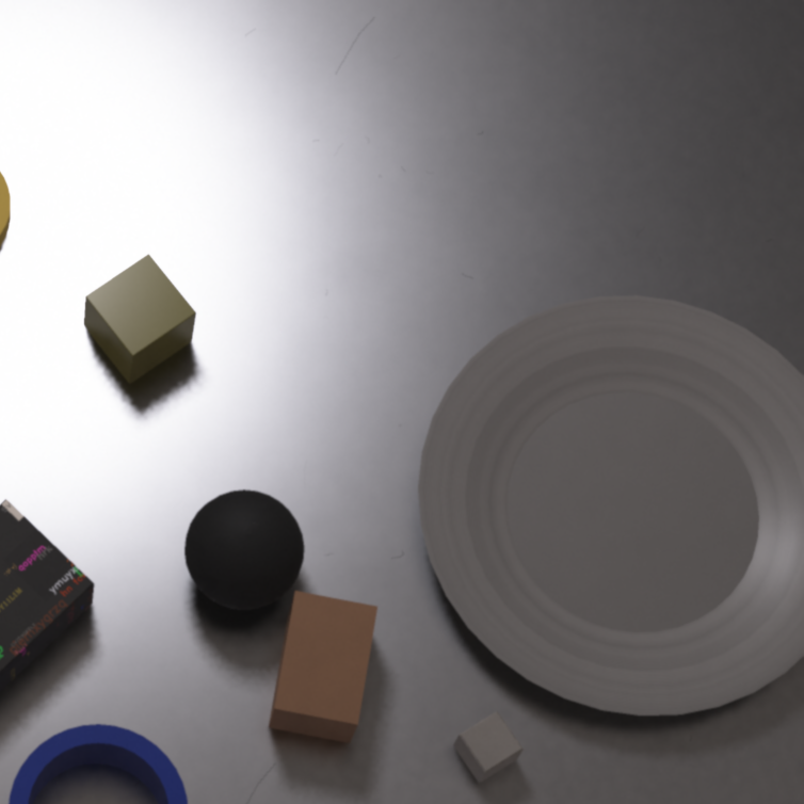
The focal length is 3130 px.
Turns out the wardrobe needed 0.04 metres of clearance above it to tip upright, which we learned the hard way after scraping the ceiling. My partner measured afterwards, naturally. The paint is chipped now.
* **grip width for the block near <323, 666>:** 0.05 metres
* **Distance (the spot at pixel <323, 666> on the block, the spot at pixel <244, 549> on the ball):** 0.08 metres
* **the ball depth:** 1.71 metres
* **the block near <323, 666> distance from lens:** 1.71 metres
